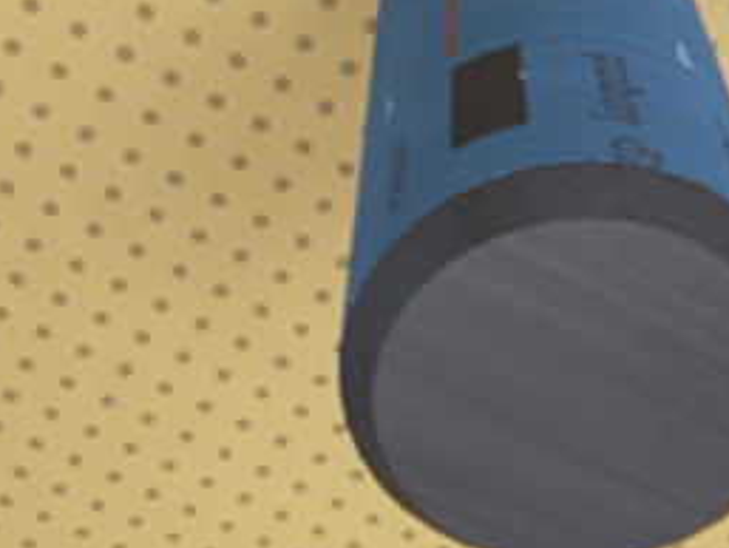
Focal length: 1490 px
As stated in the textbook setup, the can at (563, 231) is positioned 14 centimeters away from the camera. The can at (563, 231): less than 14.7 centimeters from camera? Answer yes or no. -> yes
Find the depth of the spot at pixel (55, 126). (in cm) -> 27.6 centimeters
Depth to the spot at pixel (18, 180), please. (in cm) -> 28.2 centimeters
